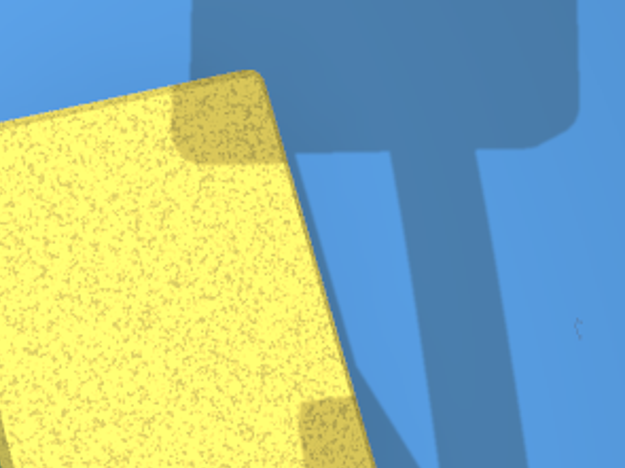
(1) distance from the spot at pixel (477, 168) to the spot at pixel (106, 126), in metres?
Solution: 0.109
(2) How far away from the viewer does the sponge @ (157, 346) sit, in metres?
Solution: 0.224
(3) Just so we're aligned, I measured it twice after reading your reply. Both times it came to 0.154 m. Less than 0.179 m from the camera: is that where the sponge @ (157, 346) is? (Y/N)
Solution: Y
